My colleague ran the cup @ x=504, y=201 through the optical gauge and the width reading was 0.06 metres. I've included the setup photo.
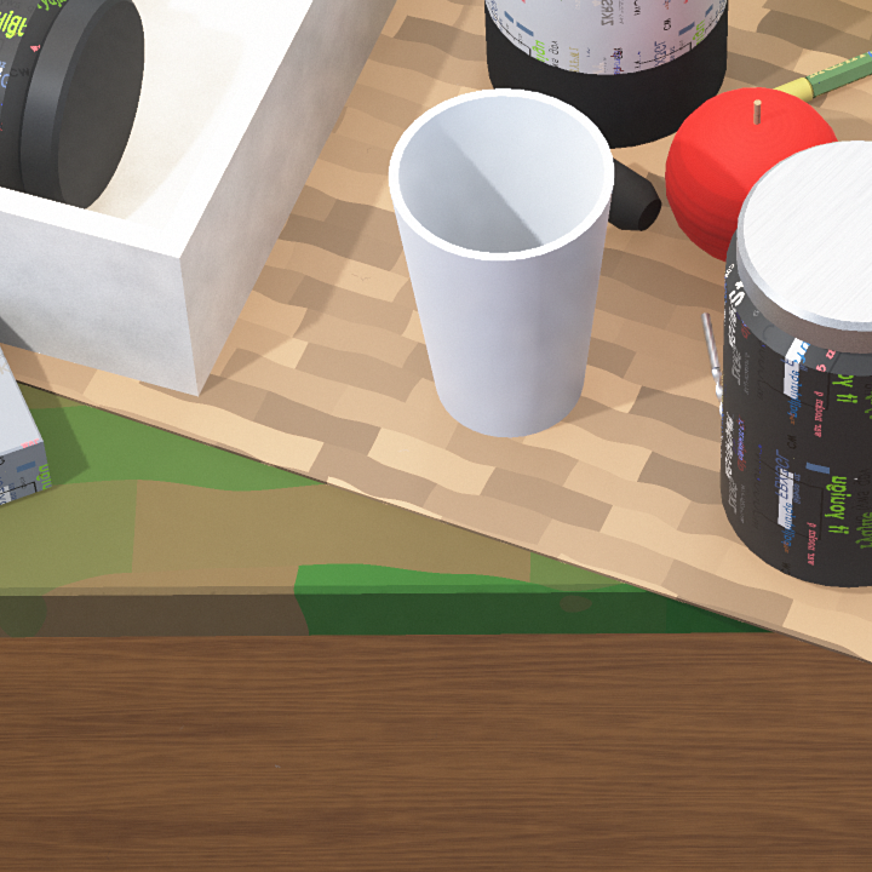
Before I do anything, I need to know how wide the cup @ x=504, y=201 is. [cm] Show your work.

Physical size ~ 6.0 cm (your figure)
No estimate is needed, so the answer is 6.0 cm.
